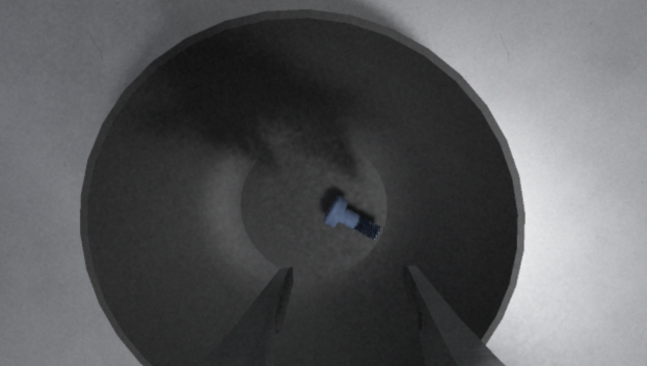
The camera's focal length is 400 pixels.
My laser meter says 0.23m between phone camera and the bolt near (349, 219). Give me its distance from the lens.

The bolt near (349, 219) is at a depth of 0.23m.

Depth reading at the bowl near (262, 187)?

The z-distance from the camera to the bowl near (262, 187) is 0.243m.

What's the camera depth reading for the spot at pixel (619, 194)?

Along the camera's viewing axis, the spot at pixel (619, 194) is 0.234m out.

